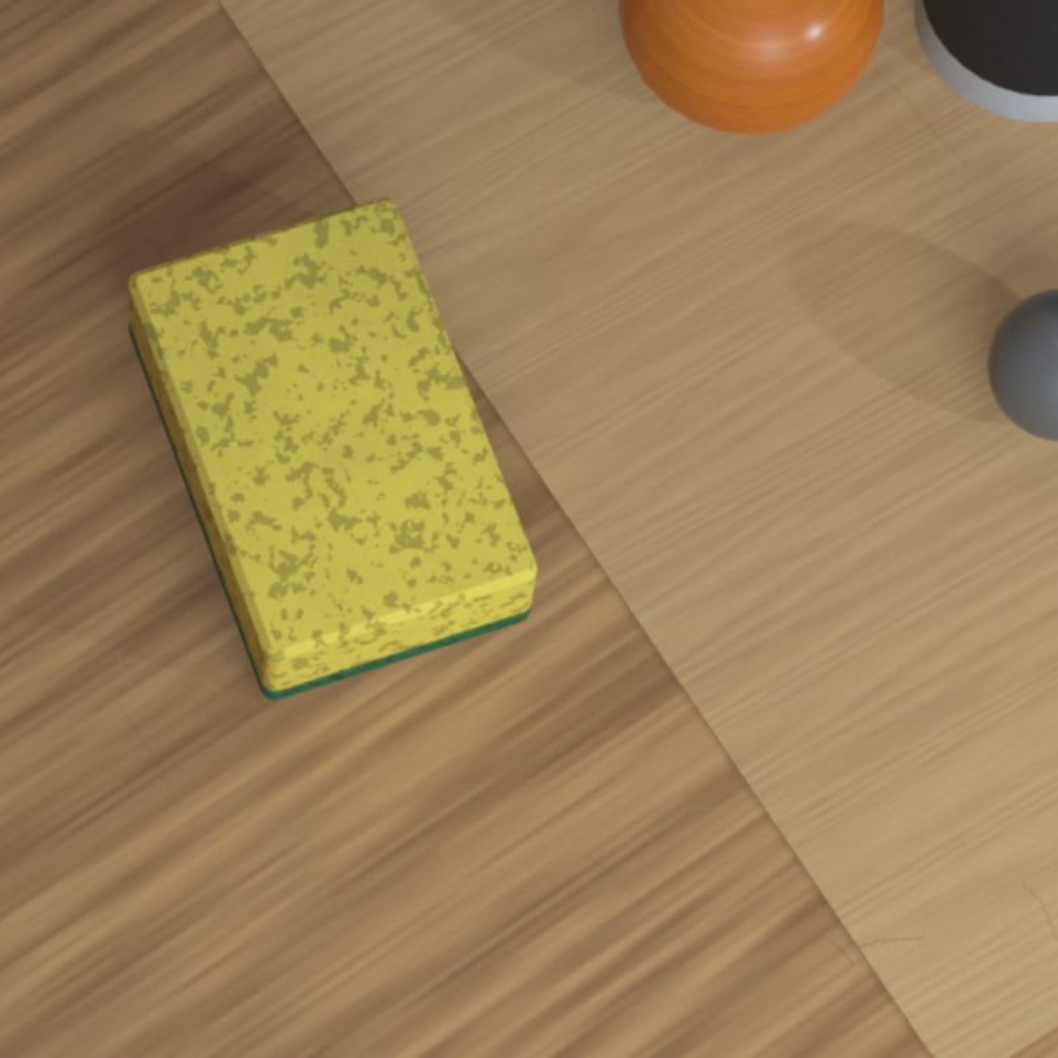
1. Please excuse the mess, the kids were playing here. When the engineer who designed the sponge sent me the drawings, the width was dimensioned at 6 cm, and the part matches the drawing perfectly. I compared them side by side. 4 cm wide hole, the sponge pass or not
no
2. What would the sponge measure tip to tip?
Along its longest axis, the sponge measures 9 cm.
